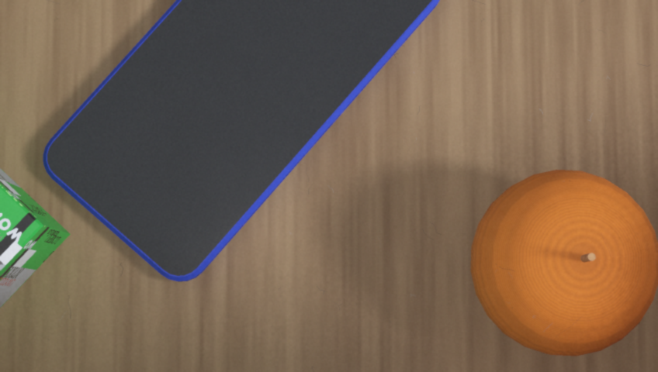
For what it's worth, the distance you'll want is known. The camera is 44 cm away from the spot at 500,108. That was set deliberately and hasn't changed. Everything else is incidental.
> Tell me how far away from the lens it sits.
44 cm.
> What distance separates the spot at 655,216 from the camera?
43.6 cm.
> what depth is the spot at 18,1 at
44.2 cm.
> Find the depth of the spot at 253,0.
43.5 cm.
